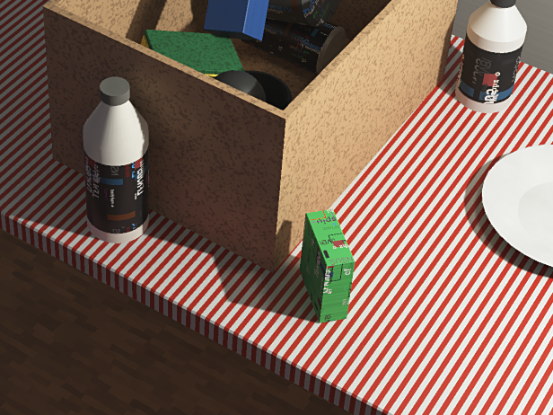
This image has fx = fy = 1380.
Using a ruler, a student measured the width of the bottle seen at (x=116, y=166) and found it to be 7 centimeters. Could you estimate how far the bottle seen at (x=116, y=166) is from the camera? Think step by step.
Physical size = 7.0 cm (as stated)
Edges: (85, 160), (148, 159)
Size in pixels = √((148 − 85)² + (160 − 159)²) = 63 px
Depth = focal length × physical size ÷ size in pixels = 1380 × 7.0 ÷ 63 = 153.3 cm
